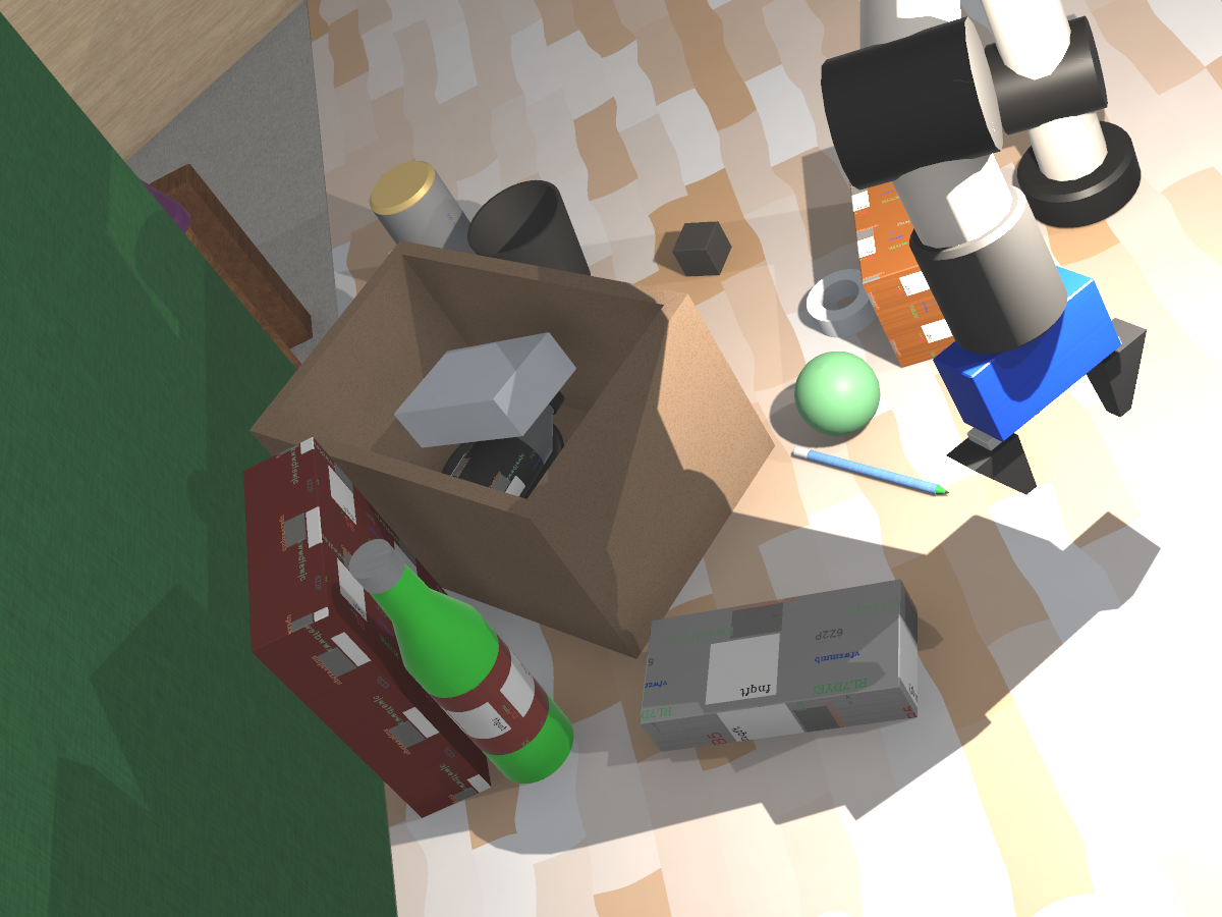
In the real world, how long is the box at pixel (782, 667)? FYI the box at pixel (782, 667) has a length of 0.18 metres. 0.18 metres.
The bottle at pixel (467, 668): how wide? 0.057 metres.
